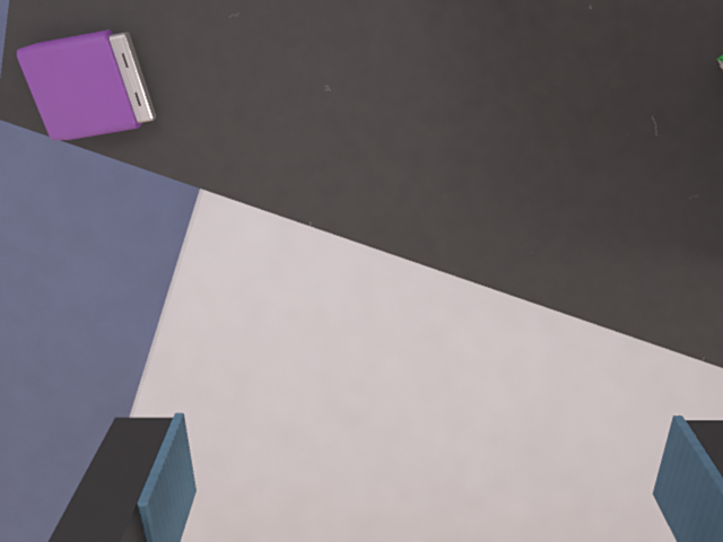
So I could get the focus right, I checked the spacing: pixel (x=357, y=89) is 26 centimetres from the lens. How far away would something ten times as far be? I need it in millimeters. 2600 mm
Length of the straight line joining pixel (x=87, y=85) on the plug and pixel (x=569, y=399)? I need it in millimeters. 267 mm
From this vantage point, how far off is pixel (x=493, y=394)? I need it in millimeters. 335 mm
